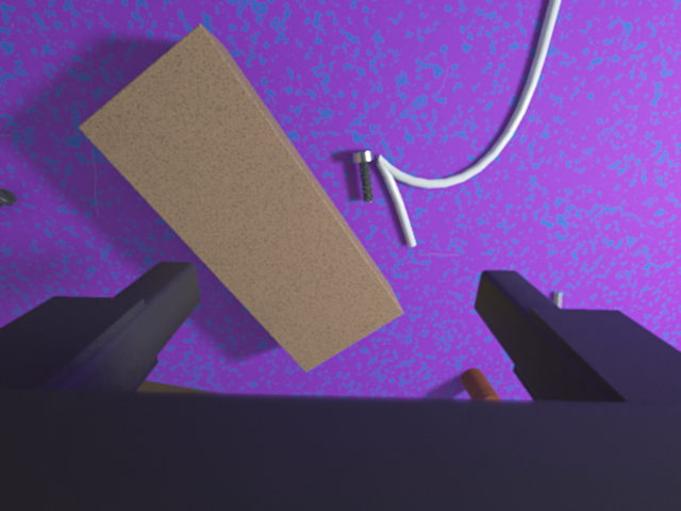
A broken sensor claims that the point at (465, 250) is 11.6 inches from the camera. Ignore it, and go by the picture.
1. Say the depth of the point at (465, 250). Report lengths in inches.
10.3 inches
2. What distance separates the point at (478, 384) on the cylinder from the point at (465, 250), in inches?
4.9 inches
